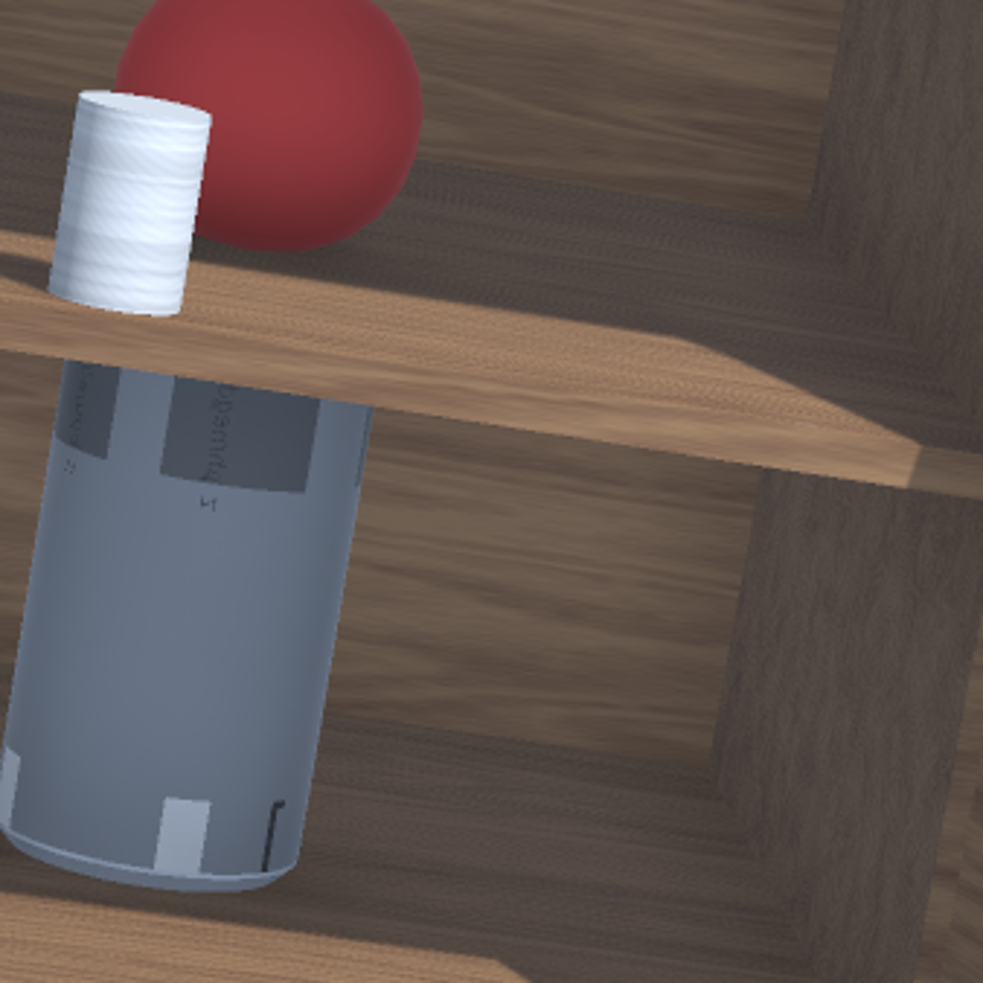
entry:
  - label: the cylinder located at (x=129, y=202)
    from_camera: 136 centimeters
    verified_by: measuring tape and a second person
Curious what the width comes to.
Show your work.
Depth = 136.0 cm (from the question)
Edge pixels: (66, 193), (192, 213)
Size in the image = √((192 - 66)² + (213 - 193)²) = 128 px
Focal length ≈ 6990 px
Real size = depth · size in the image / focal length = 136.0 · 128 / 6990 = 2.5 cm
